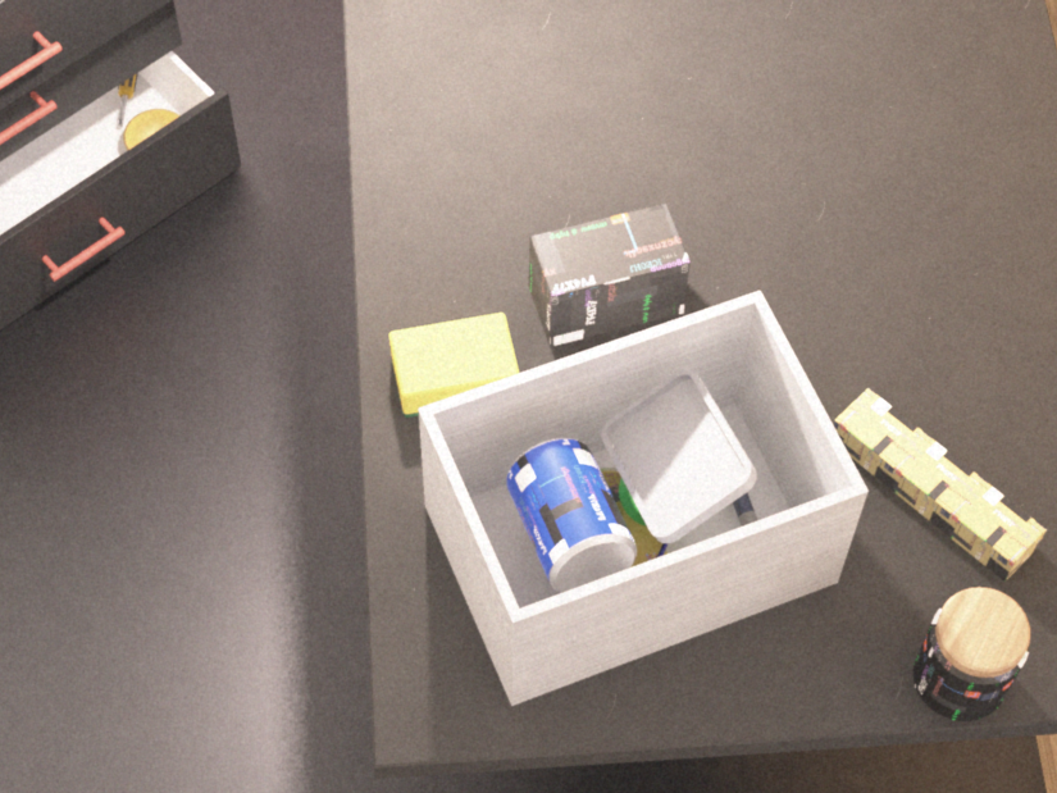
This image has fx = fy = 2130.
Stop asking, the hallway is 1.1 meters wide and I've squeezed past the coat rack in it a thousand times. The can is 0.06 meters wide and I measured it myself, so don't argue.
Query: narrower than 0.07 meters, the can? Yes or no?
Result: Yes.
